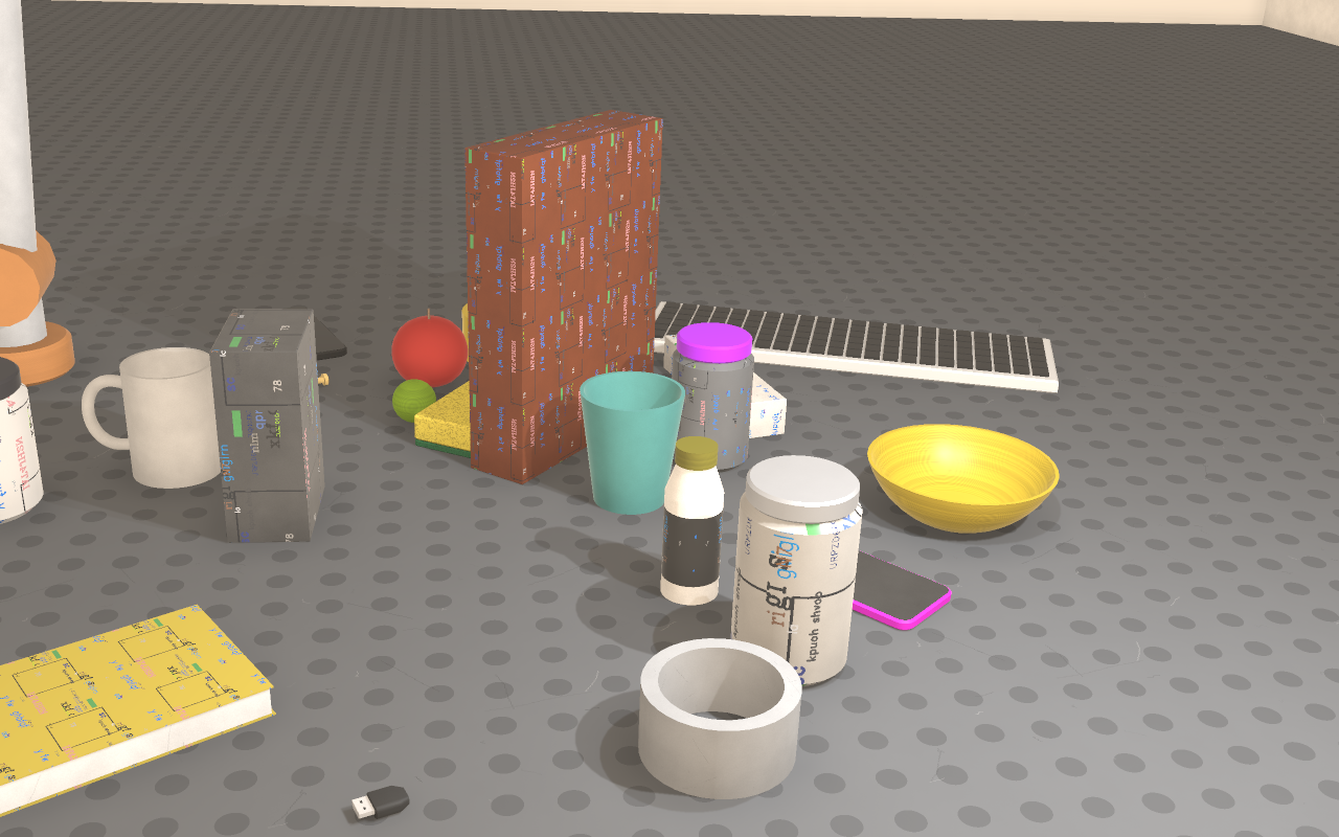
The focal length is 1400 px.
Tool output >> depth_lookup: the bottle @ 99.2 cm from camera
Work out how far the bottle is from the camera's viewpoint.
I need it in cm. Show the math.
Distance from the camera: about 99.2 cm (given)
No estimate is needed, so the answer is 99.2 cm.
